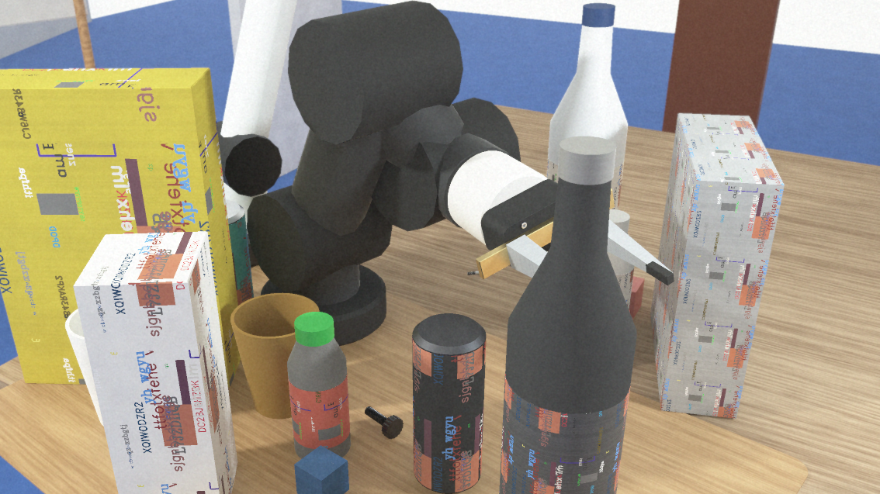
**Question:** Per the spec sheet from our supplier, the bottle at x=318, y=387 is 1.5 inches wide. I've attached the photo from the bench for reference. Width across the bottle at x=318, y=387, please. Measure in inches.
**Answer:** 1.5 inches.

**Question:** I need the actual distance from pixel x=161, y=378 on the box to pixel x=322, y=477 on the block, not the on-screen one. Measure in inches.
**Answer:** 4.9 inches.

